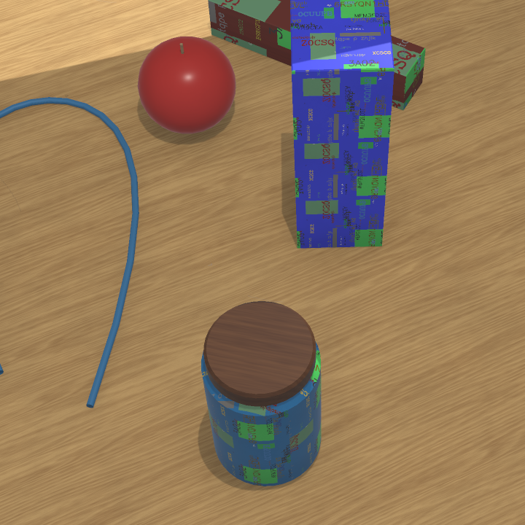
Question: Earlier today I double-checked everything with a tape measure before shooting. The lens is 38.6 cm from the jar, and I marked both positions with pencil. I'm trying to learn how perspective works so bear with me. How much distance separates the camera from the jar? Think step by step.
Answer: Depth ≈ 38.6 cm (your figure)
There's nothing to calculate: the depth is 38.6 cm.
